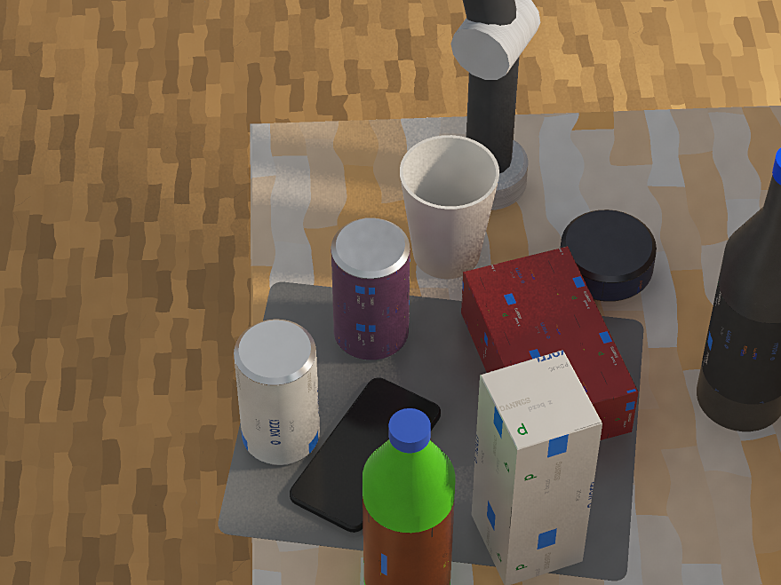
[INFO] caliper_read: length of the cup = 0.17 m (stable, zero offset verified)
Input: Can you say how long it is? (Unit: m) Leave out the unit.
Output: 0.17
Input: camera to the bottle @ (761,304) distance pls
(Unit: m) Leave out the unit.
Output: 2.04
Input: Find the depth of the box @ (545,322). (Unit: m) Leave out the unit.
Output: 2.22
